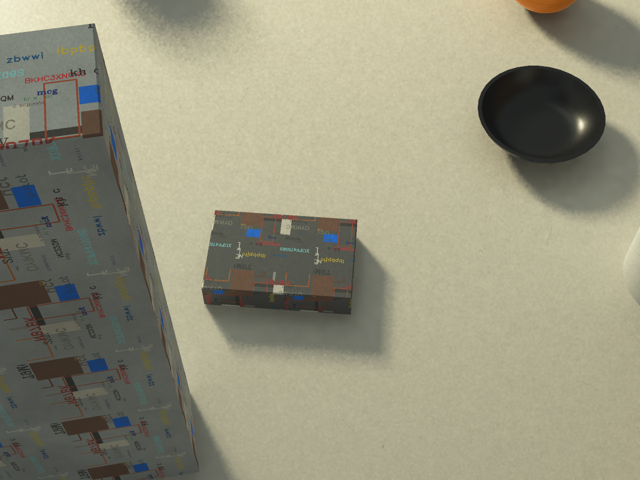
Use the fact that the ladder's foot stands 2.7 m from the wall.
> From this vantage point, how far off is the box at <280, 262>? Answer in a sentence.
The box at <280, 262> has a depth from the camera of 0.652 m.
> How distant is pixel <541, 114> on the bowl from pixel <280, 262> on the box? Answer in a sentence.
In the real scene, pixel <280, 262> on the box and pixel <541, 114> on the bowl are separated by 0.247 m, point to point.
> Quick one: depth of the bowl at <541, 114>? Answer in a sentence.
The camera is separated from the bowl at <541, 114> by 0.749 m.
